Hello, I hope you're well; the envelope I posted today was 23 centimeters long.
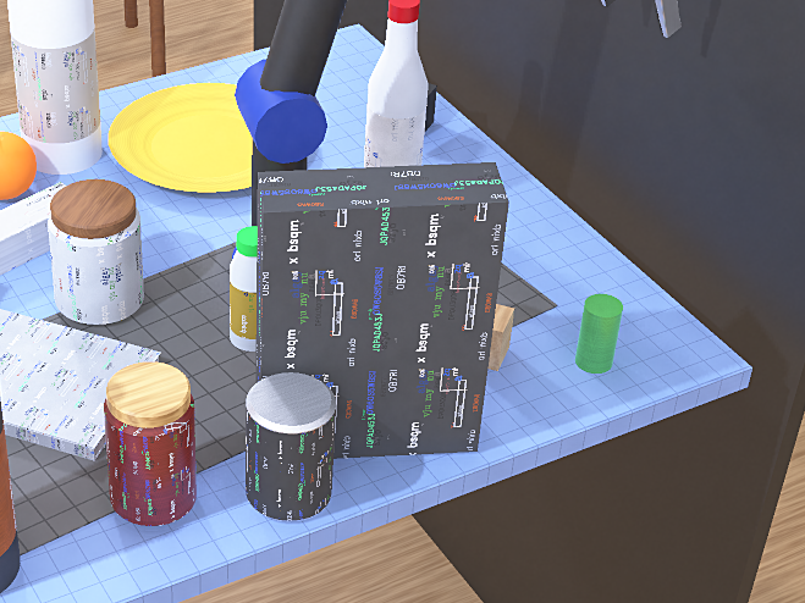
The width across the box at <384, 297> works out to 20 centimeters.
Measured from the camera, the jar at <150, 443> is 134 centimeters away.
